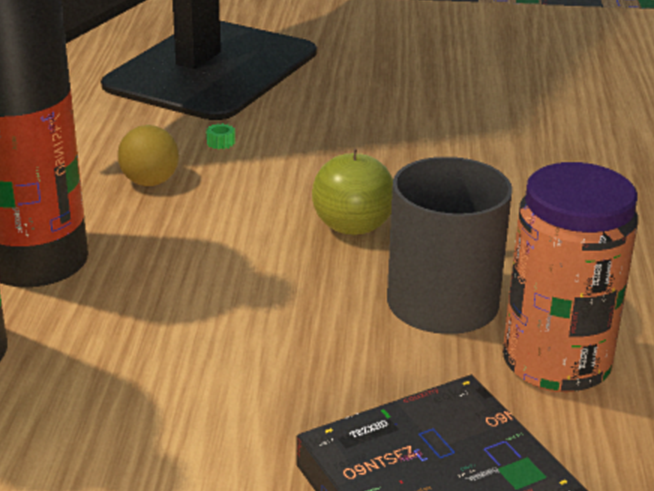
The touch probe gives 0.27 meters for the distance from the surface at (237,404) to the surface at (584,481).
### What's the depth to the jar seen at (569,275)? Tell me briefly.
0.887 meters.

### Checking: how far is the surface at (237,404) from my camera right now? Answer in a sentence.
That's 0.934 meters.

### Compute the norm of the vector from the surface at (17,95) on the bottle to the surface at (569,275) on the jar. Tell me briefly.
0.466 meters

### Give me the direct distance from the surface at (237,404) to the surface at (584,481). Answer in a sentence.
I get 0.27 meters.

